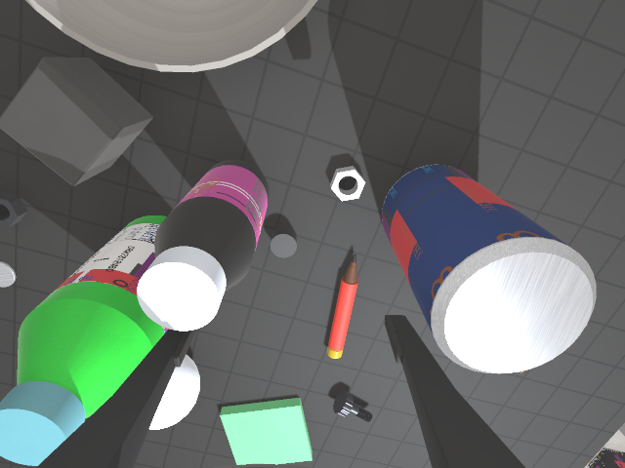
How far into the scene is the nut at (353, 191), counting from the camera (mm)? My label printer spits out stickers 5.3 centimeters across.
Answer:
about 252 mm
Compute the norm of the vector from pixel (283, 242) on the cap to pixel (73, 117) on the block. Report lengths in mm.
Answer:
about 136 mm
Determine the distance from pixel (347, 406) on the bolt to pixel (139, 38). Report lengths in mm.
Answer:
about 292 mm
